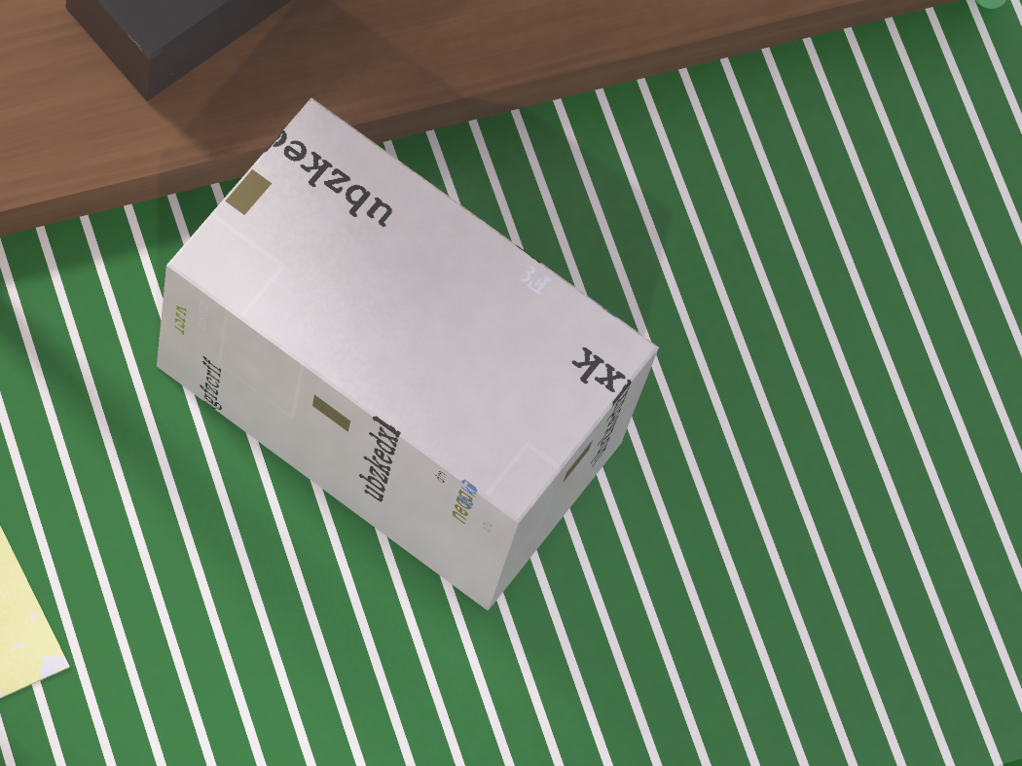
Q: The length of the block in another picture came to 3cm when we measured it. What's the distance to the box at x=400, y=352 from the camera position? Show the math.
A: Physical size ≈ 13.4 cm
Endpoints: (212, 212), (585, 488)
Size in the image = √((585 - 212)² + (488 - 212)²) = 464 px
Focal length ≈ 4080 px
Depth = focal length · physical size / size in the image = 4080 · 13.4 / 464 = 117.8 cm
